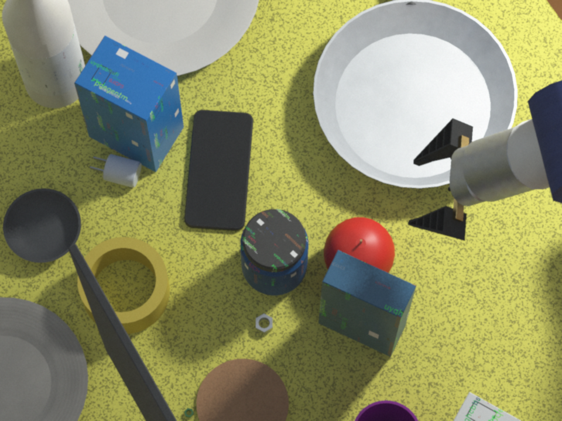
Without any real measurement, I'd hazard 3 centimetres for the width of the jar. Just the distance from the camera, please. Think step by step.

Physical span: about 7.5 cm
Edges: (240, 252), (307, 252)
Apparent span = 307 - 240 = 67 px
Focal length: about 1790 px
Depth = focal length * physical span / apparent span = 1790 * 7.5 / 67 = 200.4 cm
